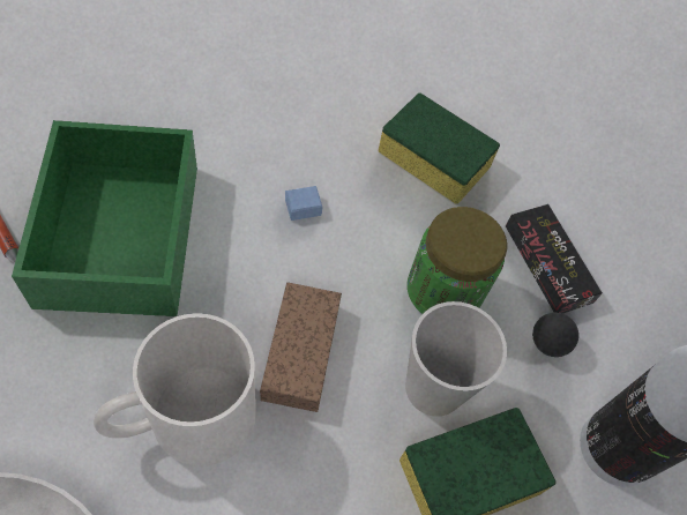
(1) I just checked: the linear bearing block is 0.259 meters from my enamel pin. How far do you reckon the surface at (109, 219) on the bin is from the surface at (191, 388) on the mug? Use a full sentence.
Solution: The vector from the surface at (109, 219) on the bin to the surface at (191, 388) on the mug has a length of 0.188 meters.
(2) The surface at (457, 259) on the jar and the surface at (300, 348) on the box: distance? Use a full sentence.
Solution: Measured point to point, the surface at (457, 259) on the jar and the surface at (300, 348) on the box are 0.15 meters apart.
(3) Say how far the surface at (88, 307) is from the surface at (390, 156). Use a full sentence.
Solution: Going straight from the surface at (88, 307) to the surface at (390, 156) covers 0.33 meters.
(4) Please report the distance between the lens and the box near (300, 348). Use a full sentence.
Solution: Along the camera's viewing axis, the box near (300, 348) is 0.618 meters out.
